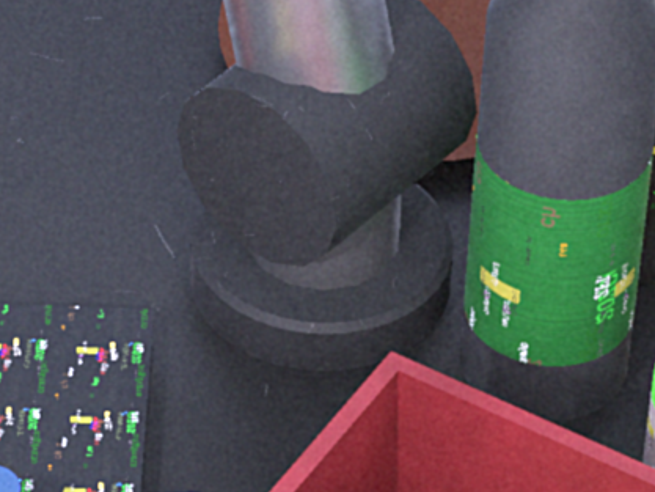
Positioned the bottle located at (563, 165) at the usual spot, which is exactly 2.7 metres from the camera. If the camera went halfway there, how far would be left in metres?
1.35 metres
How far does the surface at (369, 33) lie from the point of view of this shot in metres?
Approx. 2.77 metres
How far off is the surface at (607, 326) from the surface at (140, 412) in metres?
Approx. 0.32 metres
